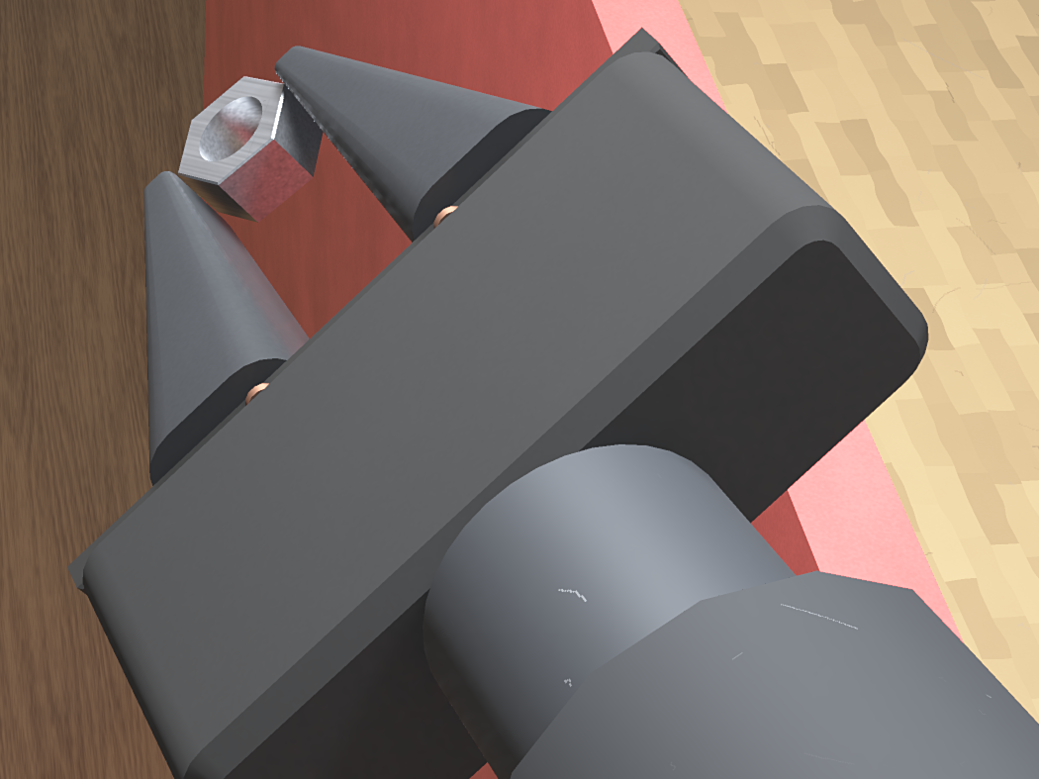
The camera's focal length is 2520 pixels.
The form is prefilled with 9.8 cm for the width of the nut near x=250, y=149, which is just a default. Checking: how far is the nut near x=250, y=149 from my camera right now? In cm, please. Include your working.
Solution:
Physical size ~ 2.1 cm
Opposite edges: (198, 193), (302, 107)
Size in the image = sqrt((302 - 198)**2 + (193 - 107)**2) = 135 px
Distance = focal length * physical size / size in the image = 2520 * 2.1 / 135 = 39.2 cm
